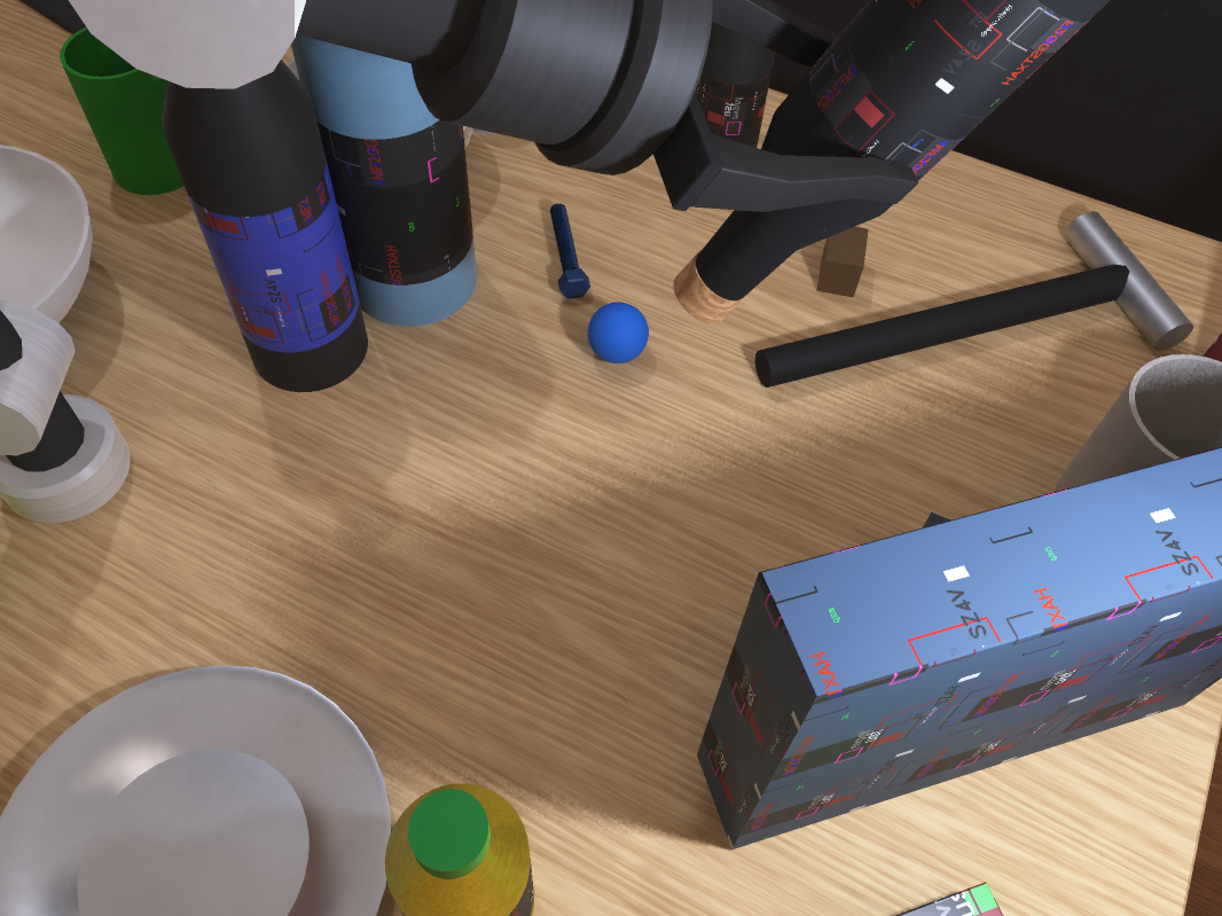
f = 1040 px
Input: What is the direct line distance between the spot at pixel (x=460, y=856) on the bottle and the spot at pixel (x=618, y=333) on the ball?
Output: ~36 centimetres.
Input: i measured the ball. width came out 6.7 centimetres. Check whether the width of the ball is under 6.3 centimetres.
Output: No.
